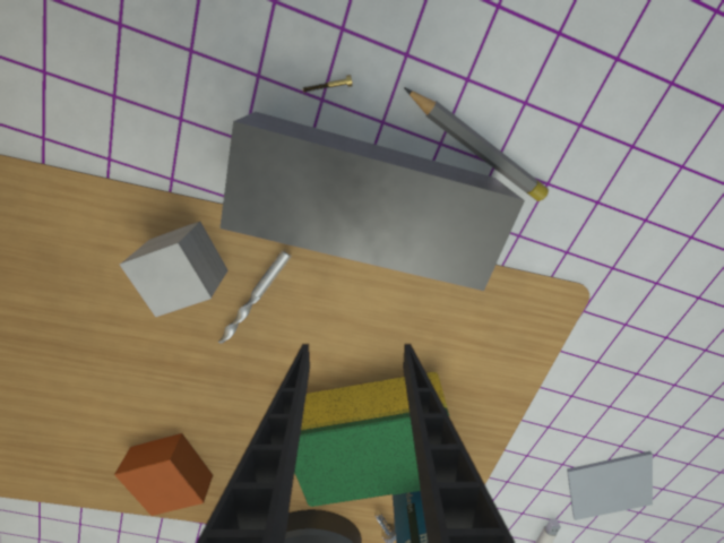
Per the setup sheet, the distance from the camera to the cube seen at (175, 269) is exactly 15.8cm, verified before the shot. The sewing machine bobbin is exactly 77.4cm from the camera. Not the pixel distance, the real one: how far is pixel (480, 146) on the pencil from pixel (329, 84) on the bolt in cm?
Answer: 6.2
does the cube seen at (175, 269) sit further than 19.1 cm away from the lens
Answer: No
